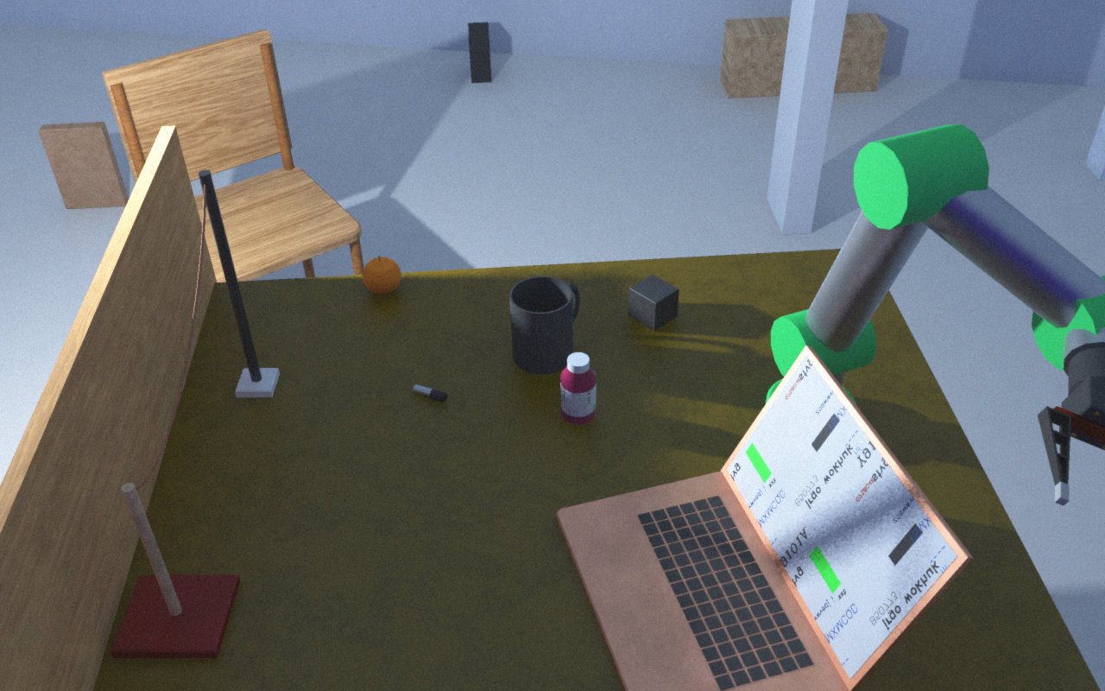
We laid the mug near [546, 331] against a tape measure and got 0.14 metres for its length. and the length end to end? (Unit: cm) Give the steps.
Real span ≈ 14.0 cm, as given
No estimate is needed, so the answer is 14.0 cm.
